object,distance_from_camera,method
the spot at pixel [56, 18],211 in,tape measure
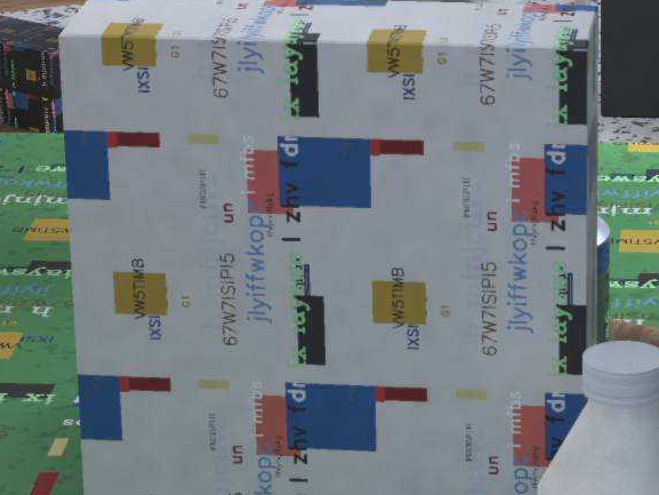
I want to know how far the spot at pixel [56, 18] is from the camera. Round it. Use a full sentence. The distance between the lens and the spot at pixel [56, 18] is 211 in.
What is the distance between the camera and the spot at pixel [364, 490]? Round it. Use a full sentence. The spot at pixel [364, 490] sits 57 in from the camera.
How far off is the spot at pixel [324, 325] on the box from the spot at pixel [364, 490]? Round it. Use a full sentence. Going straight from the spot at pixel [324, 325] on the box to the spot at pixel [364, 490] covers 3 in.
